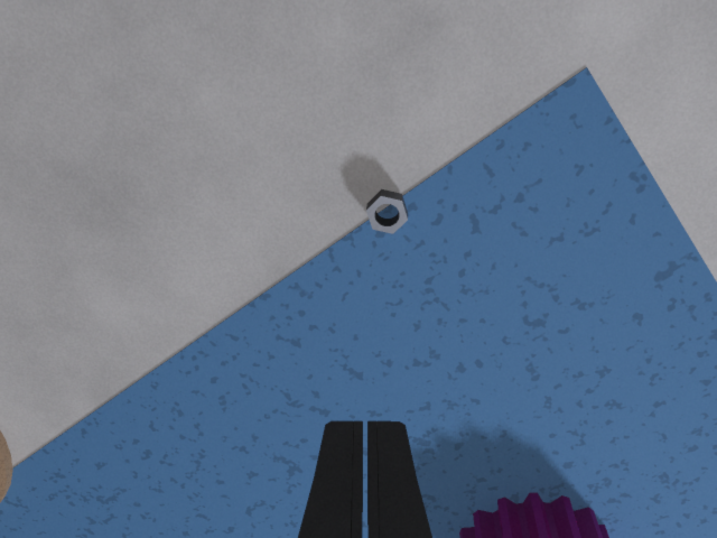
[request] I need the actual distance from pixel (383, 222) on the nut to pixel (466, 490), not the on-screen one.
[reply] Approximately 106 mm
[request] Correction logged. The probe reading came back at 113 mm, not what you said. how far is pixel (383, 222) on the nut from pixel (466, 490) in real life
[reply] 113 mm
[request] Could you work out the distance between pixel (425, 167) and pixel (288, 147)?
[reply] Approximately 38 mm
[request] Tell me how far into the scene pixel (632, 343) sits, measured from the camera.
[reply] Approximately 190 mm
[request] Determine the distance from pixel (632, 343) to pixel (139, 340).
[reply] Approximately 157 mm
